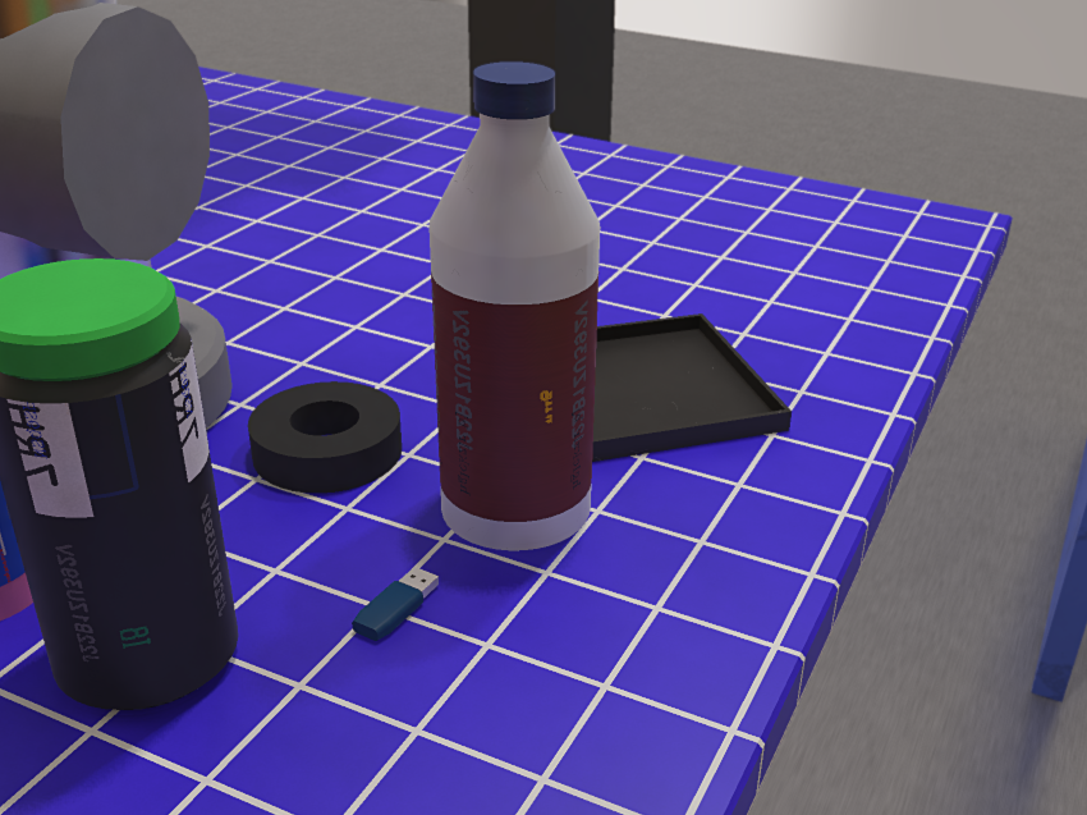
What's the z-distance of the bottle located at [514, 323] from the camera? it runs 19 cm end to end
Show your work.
Actual span ≈ 19.0 cm (your figure)
Endpoints: (514, 62), (514, 549)
Span in the image = 549 - 62 = 487 px
Focal length ≈ 1200 px
Depth = focal length · actual span / span in the image = 1200 · 19.0 / 487 = 46.8 cm
